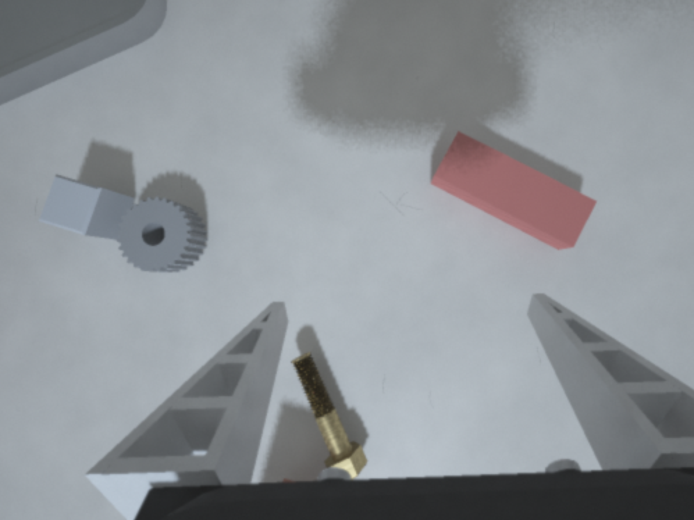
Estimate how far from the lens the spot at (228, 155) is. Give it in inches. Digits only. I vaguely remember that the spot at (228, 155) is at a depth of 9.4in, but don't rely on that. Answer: 8.4
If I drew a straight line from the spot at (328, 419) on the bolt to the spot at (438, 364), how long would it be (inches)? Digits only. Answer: 2.6
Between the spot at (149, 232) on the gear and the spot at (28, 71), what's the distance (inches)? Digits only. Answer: 4.8
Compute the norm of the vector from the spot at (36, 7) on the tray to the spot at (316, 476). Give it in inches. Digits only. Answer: 13
